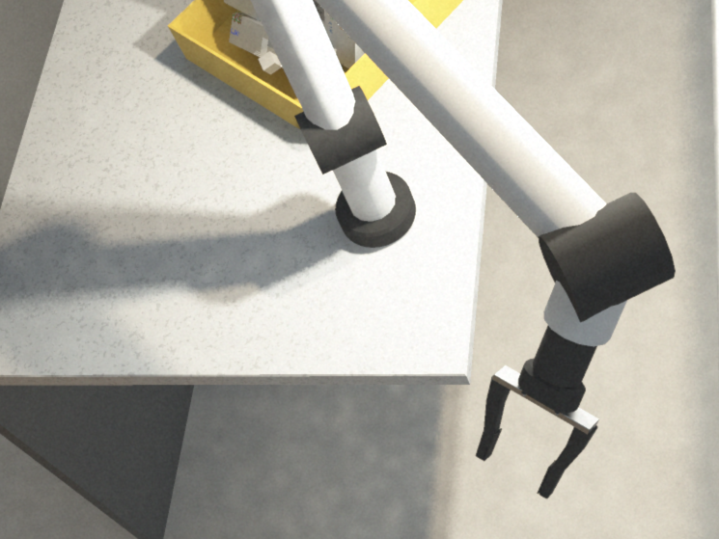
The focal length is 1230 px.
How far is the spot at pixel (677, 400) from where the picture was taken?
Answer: 221.6 cm
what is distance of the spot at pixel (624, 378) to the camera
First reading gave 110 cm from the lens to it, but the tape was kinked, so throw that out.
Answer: 226.4 cm
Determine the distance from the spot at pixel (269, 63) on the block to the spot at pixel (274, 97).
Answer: 5.2 cm
